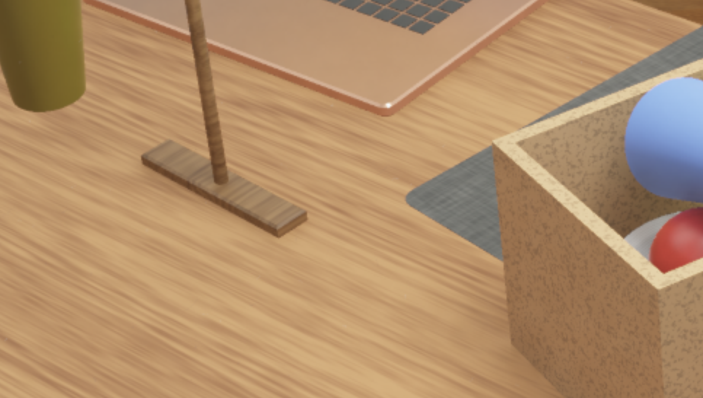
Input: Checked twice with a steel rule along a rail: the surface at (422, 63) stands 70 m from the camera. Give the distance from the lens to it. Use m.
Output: Roughly 2.2 m. The 70 m figure must have the wrong number or unit.
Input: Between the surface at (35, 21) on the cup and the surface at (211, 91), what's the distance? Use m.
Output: Roughly 0.2 m
